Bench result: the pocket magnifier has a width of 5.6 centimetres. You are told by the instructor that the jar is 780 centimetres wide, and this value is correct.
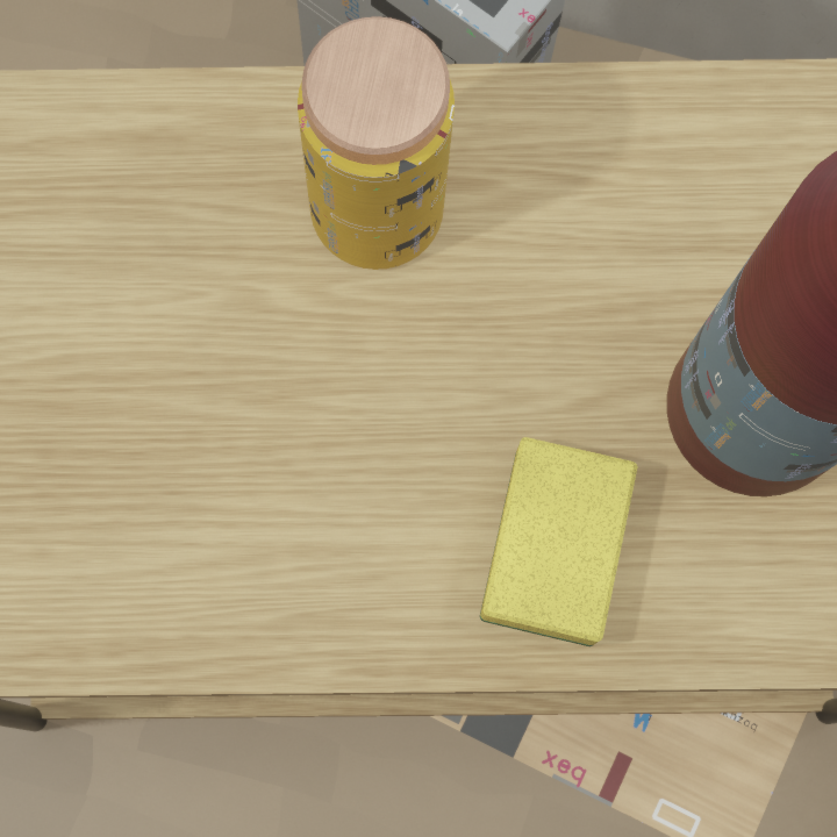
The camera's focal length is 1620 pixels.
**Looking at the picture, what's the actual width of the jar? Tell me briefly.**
Roughly 6.3 centimetres. The 780 centimetres figure must have the wrong number or unit.

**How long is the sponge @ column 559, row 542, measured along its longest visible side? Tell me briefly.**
It's 8.7 centimetres long.

